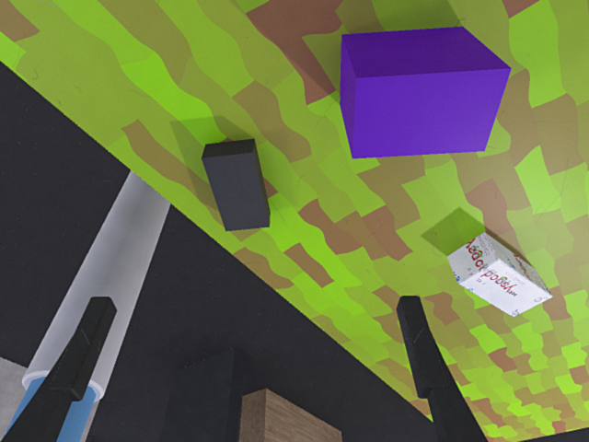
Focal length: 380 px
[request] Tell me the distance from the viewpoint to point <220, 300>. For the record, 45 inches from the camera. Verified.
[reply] 45 inches.
